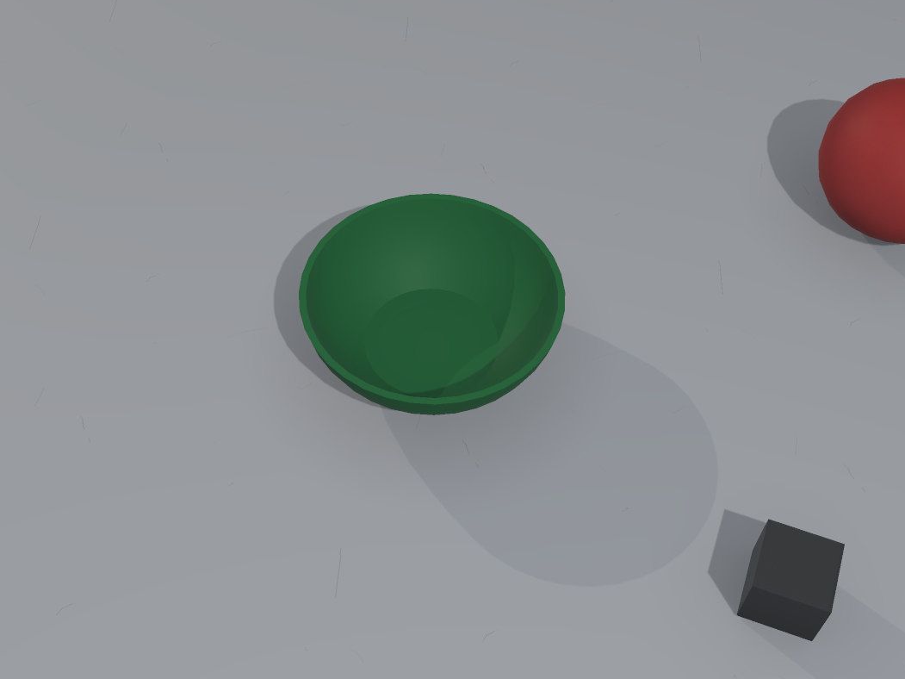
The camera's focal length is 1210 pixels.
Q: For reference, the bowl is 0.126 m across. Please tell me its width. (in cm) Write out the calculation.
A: Real span = 12.6 cm (your figure)
There's nothing to calculate: the width is 12.6 cm.
